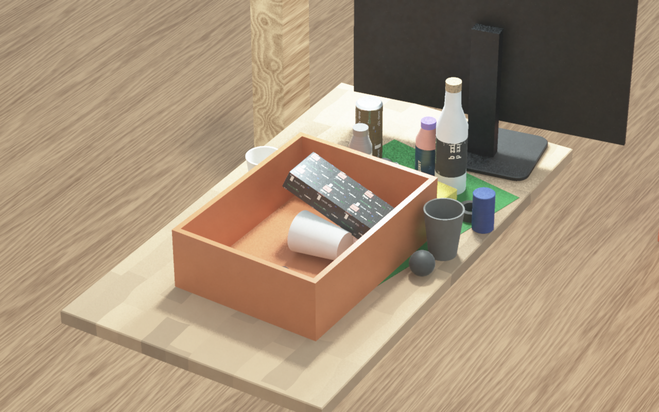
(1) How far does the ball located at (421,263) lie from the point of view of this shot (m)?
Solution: approximately 3.42 metres
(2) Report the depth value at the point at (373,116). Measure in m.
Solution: approximately 3.69 metres
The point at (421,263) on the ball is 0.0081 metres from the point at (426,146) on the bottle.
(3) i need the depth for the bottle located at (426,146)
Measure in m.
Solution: approximately 3.66 metres
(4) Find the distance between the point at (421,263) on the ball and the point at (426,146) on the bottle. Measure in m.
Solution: 0.0081 metres can't be right. It looks like about 0.33 metres.
